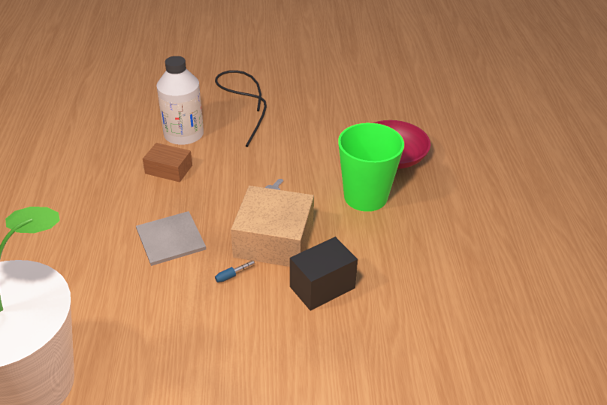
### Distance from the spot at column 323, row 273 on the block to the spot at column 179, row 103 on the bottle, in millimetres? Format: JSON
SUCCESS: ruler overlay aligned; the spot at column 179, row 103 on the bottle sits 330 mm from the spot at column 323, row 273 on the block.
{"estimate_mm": 330}

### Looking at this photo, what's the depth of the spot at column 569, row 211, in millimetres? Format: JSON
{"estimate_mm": 867}

